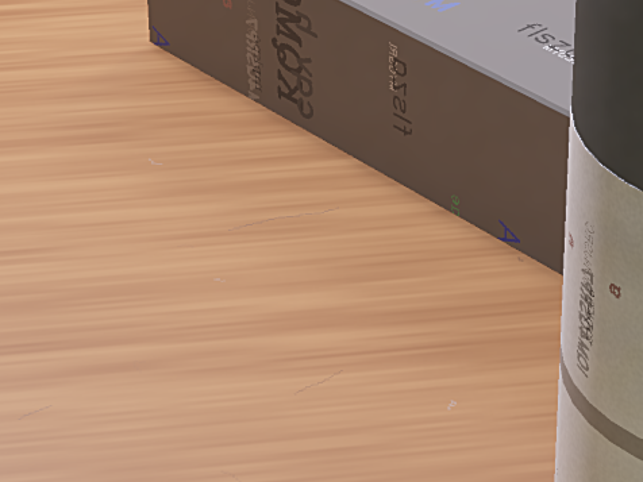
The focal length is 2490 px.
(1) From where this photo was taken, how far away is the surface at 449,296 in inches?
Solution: 20.4 in
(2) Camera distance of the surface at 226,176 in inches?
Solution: 22.1 in
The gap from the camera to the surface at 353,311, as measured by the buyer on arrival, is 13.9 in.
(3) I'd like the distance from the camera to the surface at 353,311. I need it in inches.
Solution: 13.9 in
